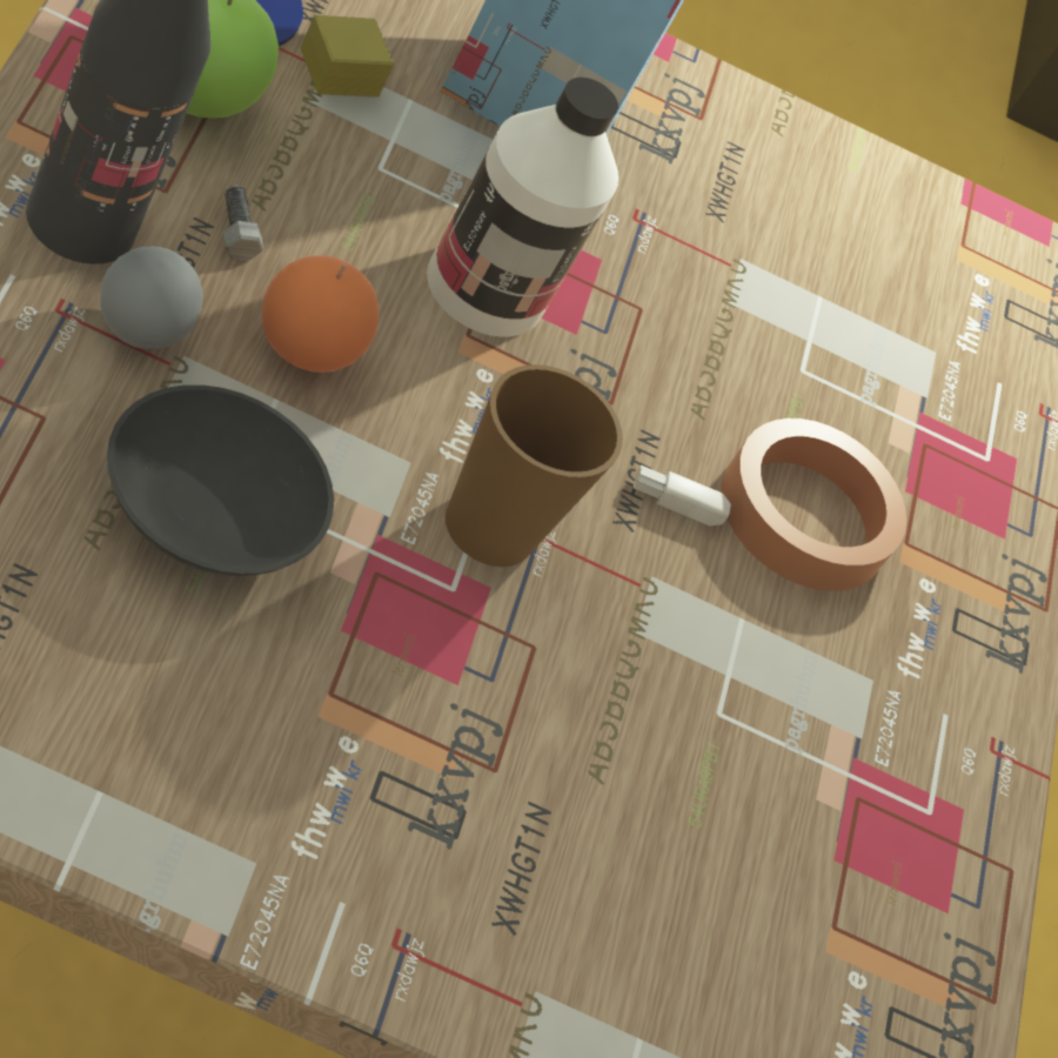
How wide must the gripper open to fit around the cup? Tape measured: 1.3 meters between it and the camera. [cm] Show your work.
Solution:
Distance from the camera ≈ 130.0 cm (as stated)
Endpoints: (479, 424), (571, 508)
Size in pixels = √((571 − 479)² + (508 − 424)²) = 125 px
Focal length ≈ 2610 px
Real size = distance from the camera × size in pixels / focal length = 130.0 × 125 / 2610 = 6.2 cm
